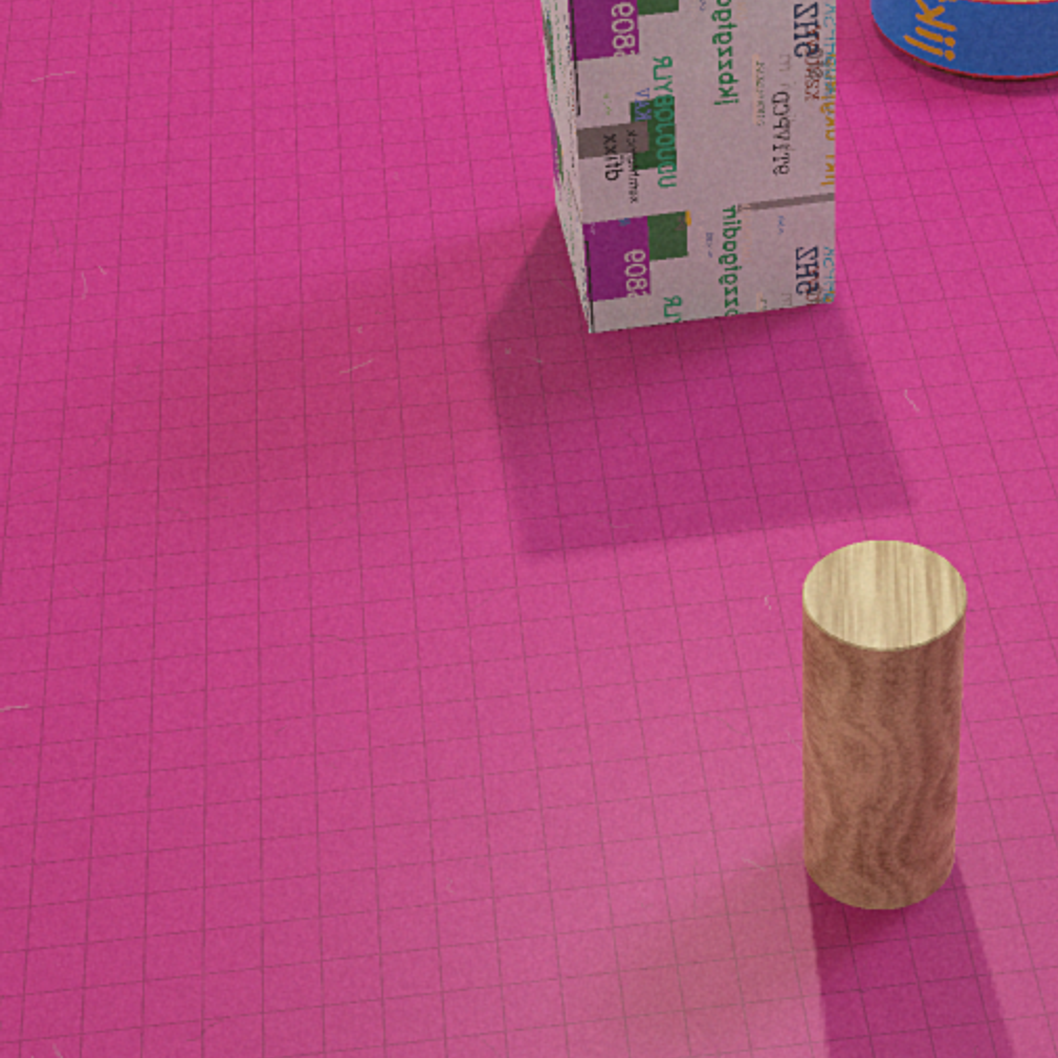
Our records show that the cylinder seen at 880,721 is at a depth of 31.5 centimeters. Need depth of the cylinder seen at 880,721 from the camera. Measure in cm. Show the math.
Depth = 31.5 cm (from the question)
There's nothing to calculate: the depth is 31.5 cm.
